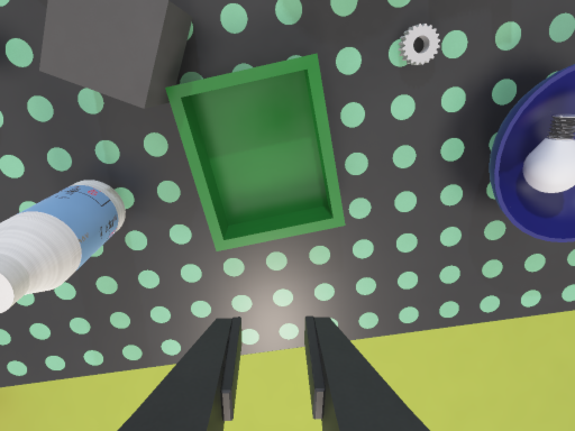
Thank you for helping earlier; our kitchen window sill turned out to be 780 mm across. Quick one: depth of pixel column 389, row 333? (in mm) around 354 mm
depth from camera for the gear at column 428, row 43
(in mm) around 255 mm
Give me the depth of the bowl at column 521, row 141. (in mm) around 286 mm
